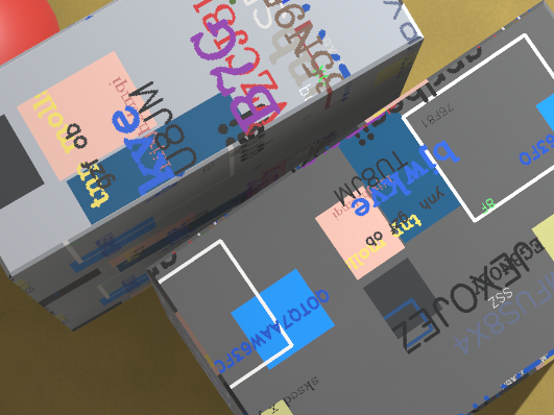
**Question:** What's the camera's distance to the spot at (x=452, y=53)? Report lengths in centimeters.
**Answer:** 65.4

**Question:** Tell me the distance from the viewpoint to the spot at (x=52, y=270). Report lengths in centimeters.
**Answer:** 49.2

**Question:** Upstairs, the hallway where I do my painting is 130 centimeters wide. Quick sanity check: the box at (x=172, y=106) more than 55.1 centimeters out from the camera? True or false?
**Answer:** false

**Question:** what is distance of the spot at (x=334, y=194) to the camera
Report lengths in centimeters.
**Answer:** 48.9

